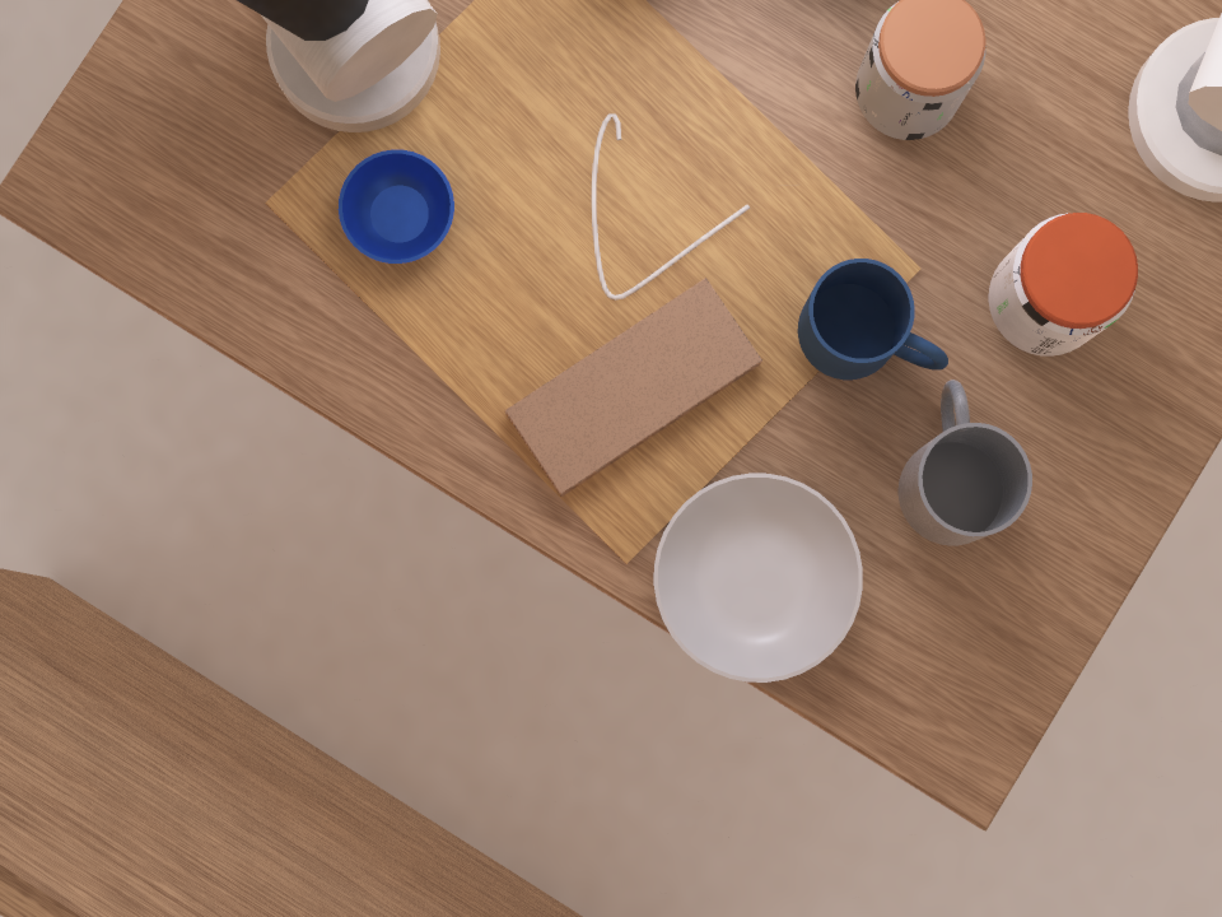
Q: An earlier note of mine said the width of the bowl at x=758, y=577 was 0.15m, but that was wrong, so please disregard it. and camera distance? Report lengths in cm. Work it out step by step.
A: Actual size: about 15.1 cm
Edge pixels: (654, 578), (862, 578)
Apparent size = 862 - 654 = 208 px
Focal length: about 2240 px
Depth = focal length * actual size / apparent size = 2240 * 15.1 / 208 = 162.6 cm
